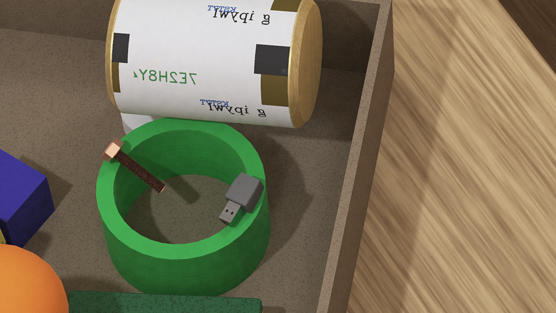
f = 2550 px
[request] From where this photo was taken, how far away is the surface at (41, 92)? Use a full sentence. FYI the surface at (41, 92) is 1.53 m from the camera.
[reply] The distance from the camera to the surface at (41, 92) is 1.53 m.
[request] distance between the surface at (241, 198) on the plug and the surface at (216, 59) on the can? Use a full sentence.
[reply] As the crow flies, the surface at (241, 198) on the plug to the surface at (216, 59) on the can is 0.08 m.
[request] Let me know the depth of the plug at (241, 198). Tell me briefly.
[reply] The camera depth at the plug at (241, 198) is 1.41 m.
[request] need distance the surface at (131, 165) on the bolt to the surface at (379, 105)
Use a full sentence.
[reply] The direct distance between the surface at (131, 165) on the bolt and the surface at (379, 105) works out to 0.15 m.
